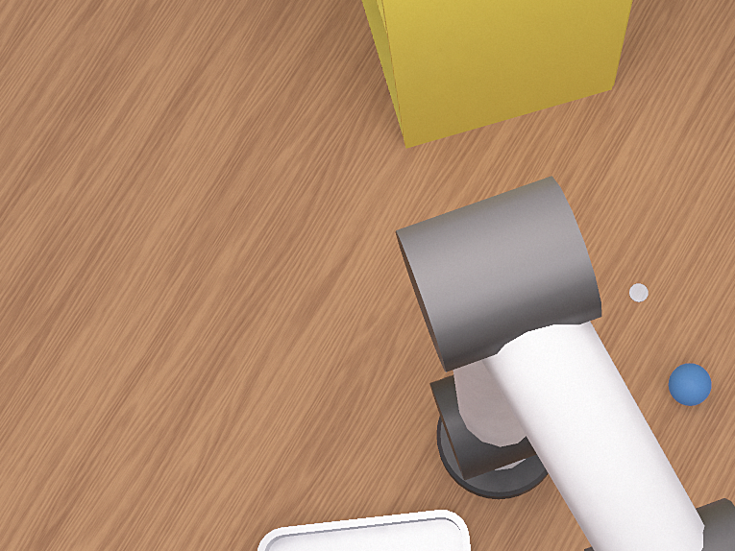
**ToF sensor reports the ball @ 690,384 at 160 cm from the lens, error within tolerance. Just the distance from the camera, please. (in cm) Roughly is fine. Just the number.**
160

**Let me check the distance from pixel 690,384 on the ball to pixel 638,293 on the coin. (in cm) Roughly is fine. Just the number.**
12

